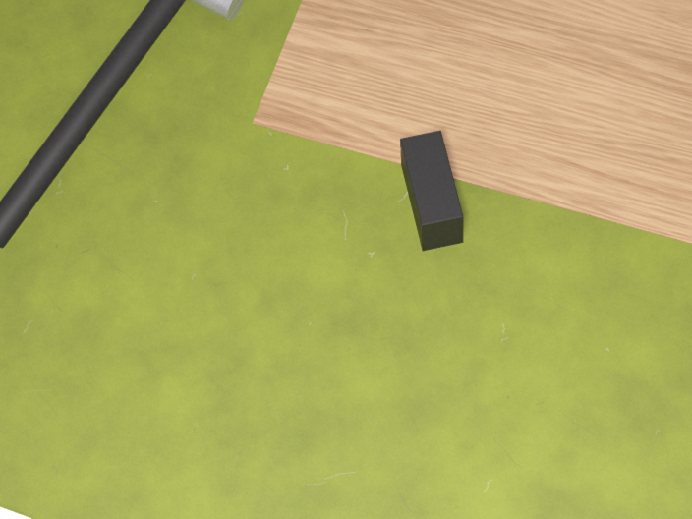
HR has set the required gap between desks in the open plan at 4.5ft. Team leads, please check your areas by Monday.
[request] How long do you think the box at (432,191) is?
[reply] ~0.3ft
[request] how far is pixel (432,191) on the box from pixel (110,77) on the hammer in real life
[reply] ~1ft
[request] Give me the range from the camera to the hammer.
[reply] ~5.2ft
